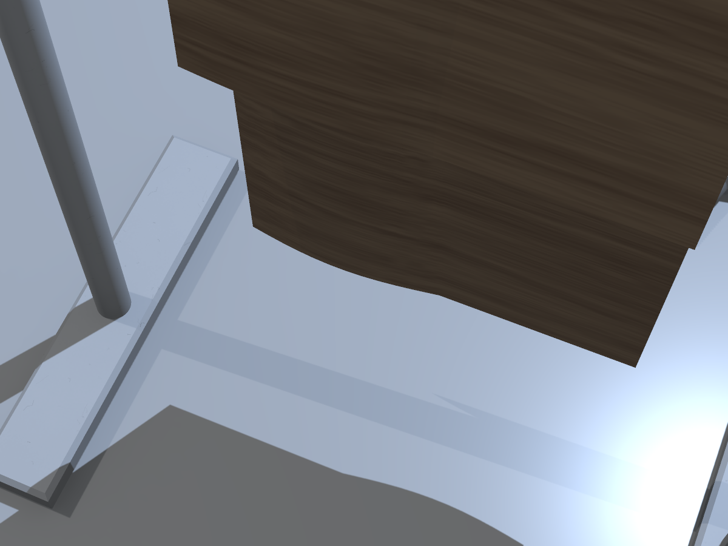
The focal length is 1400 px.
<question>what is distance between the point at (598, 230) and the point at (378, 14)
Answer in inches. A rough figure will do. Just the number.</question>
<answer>4</answer>
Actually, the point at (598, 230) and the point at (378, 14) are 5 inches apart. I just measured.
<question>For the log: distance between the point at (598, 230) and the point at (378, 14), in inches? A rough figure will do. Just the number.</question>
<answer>5</answer>
